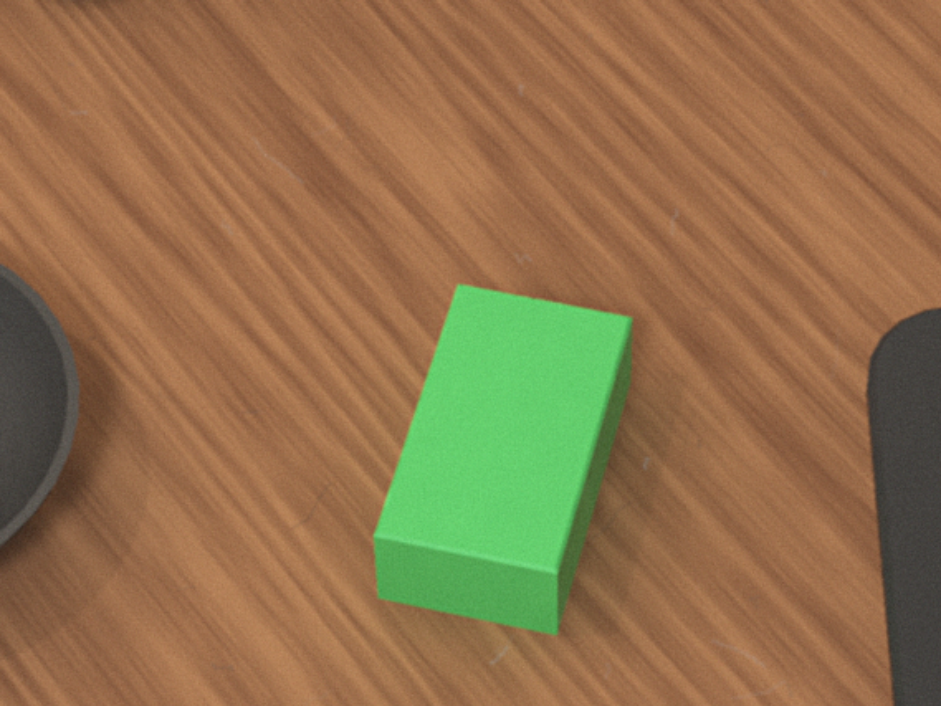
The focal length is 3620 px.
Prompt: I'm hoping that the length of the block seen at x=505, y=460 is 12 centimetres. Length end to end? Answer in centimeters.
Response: 9 cm

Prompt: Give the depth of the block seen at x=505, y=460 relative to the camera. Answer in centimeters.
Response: 94.3 cm

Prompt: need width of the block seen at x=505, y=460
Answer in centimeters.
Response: 5.3 cm

